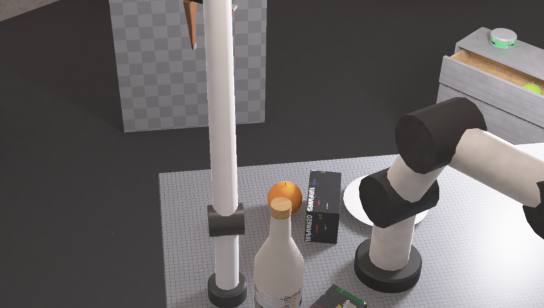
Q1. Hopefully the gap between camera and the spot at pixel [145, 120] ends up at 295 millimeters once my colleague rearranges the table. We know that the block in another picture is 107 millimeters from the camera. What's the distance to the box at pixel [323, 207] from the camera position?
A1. ~1420 millimeters.

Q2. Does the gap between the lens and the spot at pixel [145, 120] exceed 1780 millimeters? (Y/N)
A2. Y.

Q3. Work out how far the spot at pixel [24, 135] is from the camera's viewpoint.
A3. ~2926 millimeters.

